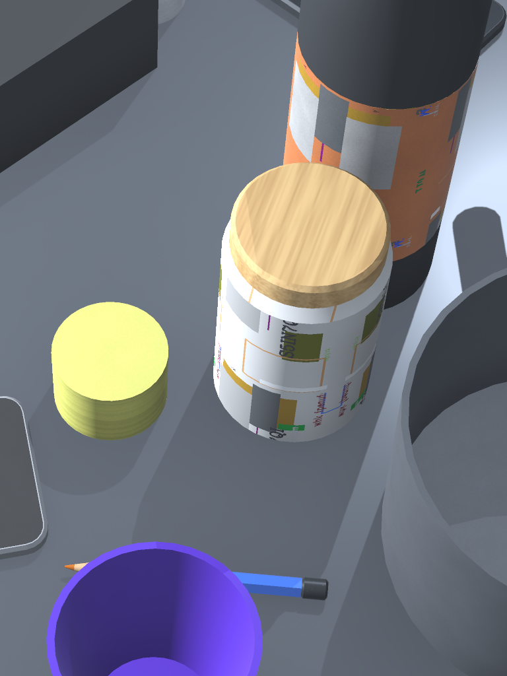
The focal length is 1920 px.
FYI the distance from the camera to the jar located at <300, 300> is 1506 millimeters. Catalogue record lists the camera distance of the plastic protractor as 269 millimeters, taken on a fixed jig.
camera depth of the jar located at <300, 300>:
1506 millimeters
